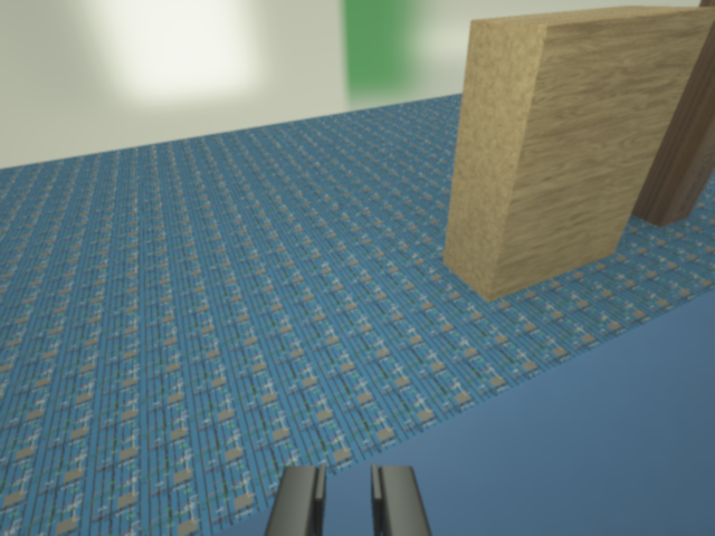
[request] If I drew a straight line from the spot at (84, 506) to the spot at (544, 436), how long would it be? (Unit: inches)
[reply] Somewhere around 54.7 inches.
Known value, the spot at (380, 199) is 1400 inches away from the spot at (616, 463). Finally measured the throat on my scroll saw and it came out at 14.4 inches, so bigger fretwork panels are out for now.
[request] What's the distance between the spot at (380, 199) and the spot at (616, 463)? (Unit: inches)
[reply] Roughly 97 inches. The 1400 inches figure must have the wrong number or unit.
